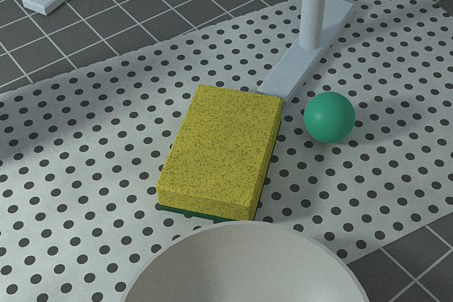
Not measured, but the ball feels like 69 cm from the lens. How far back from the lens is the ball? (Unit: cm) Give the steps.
True size ~ 4.2 cm
Opposite edges: (303, 117), (355, 117)
Apparent size = 355 - 303 = 52 px
Focal length ~ 630 px
Distance = focal length * true size / apparent size = 630 * 4.2 / 52 = 50.9 cm
